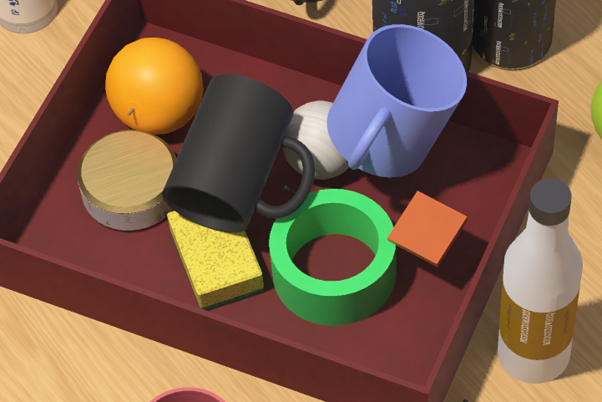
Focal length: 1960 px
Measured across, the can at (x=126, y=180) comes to 0.07m.
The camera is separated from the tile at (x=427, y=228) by 1.6m.
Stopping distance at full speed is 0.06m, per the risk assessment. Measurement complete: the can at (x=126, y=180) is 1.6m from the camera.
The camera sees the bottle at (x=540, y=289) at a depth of 1.43m.
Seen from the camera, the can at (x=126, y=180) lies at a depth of 1.6m.
